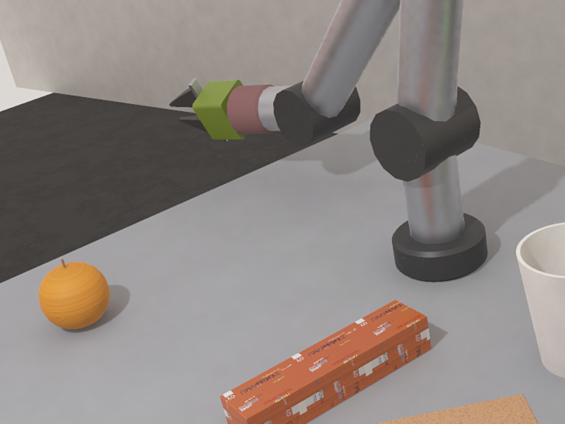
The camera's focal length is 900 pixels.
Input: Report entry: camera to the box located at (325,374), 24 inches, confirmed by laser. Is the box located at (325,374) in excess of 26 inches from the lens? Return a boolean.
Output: False
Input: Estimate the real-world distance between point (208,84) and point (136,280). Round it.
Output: 10 inches
